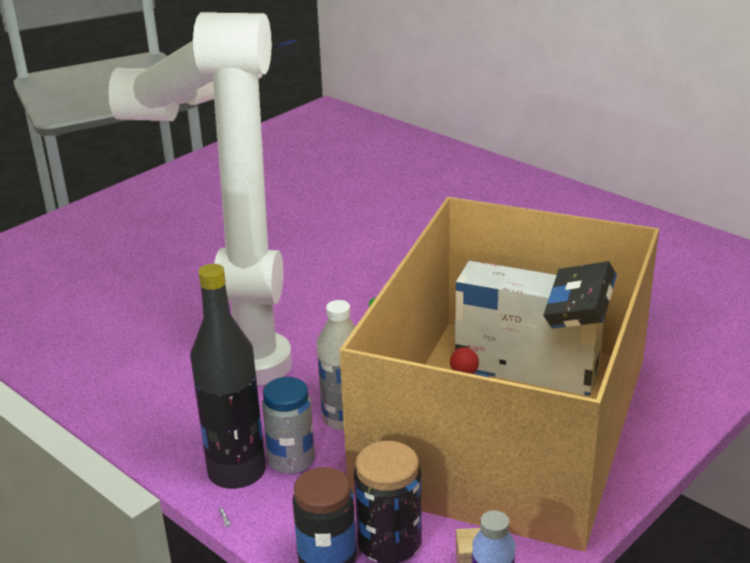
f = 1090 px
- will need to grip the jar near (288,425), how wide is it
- The width across the jar near (288,425) works out to 0.06 metres.
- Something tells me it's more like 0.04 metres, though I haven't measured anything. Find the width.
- The jar near (288,425) has a width of 0.06 metres.
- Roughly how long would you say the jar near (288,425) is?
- The span of the jar near (288,425) along its longest direction is 0.13 metres.
